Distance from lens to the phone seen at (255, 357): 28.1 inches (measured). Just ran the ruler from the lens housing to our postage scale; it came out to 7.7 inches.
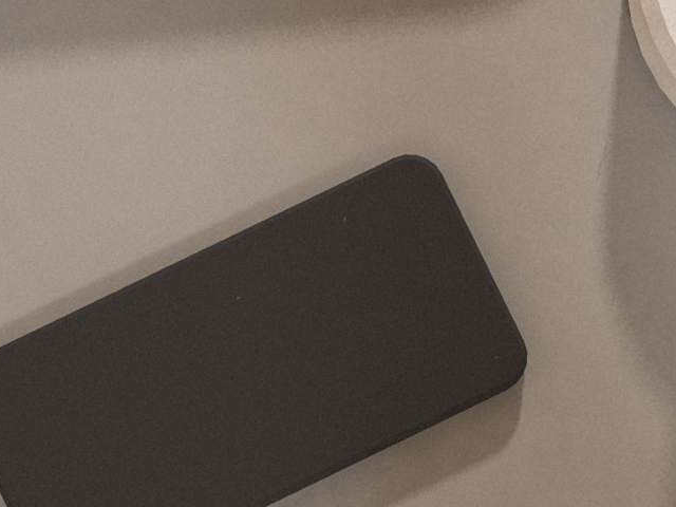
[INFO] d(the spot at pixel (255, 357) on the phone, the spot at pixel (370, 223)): 1.7 inches.
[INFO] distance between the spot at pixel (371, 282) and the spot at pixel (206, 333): 1.7 inches.
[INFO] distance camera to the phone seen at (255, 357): 28.1 inches.
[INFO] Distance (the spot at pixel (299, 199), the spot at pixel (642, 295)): 3.5 inches.
